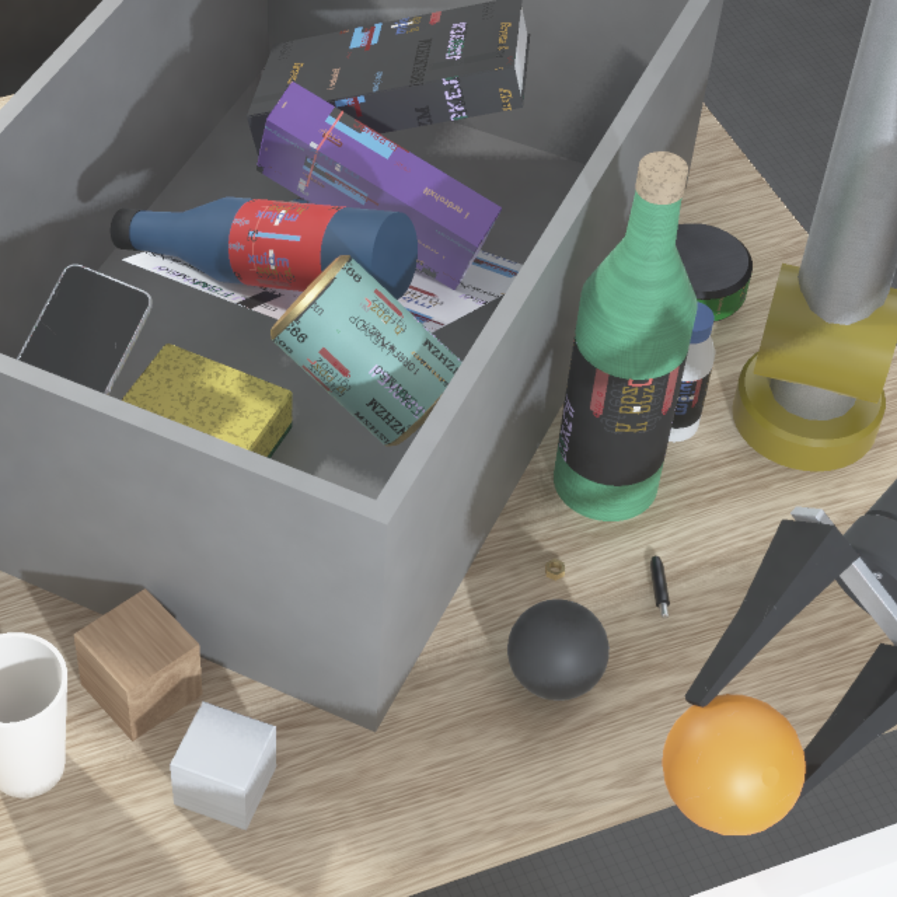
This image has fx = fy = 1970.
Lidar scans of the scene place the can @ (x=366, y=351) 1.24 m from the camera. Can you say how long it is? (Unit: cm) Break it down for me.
Distance ~ 124.0 cm (from the question)
Edges: (304, 292), (430, 410)
Size in the image = sqrt((430 - 304)**2 + (410 - 292)**2) = 173 px
True size = distance * size in the image / focal length = 124.0 * 173 / 1970 = 10.9 cm
